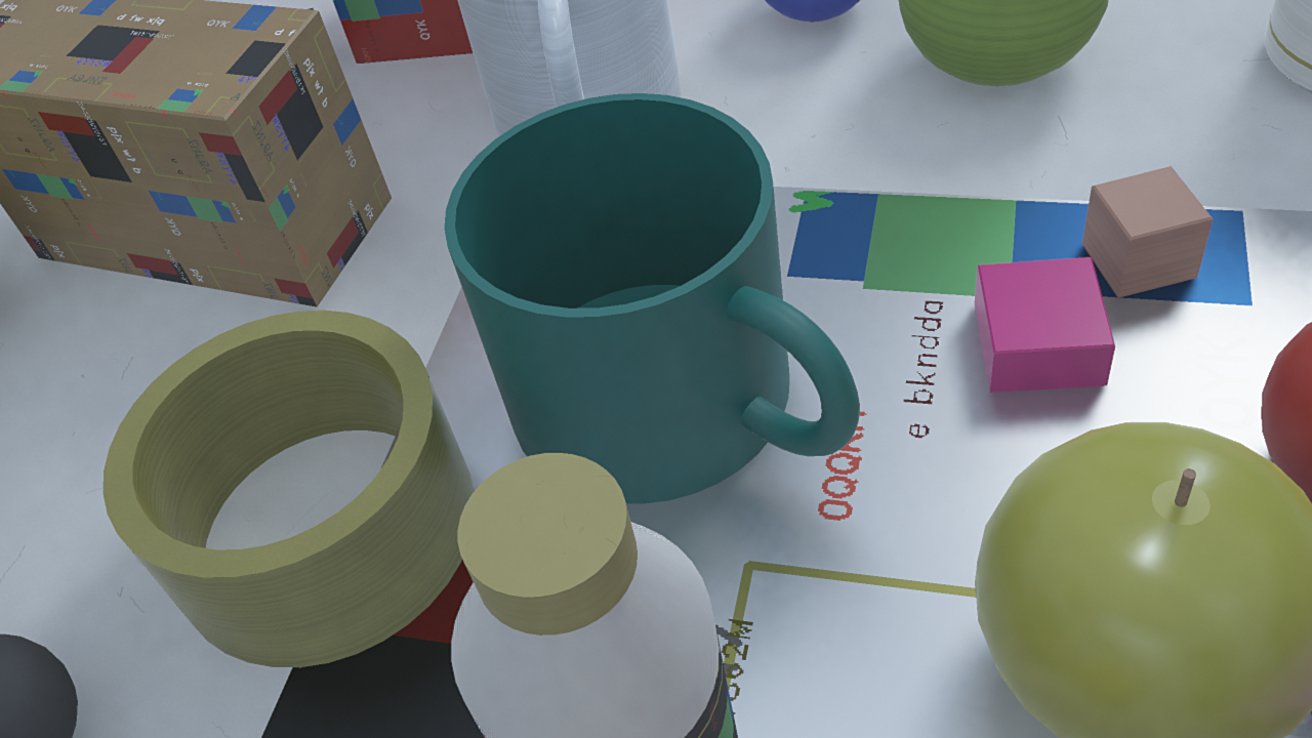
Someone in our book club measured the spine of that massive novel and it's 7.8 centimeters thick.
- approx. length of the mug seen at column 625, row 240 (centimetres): 12
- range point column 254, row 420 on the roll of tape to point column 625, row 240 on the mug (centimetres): 13
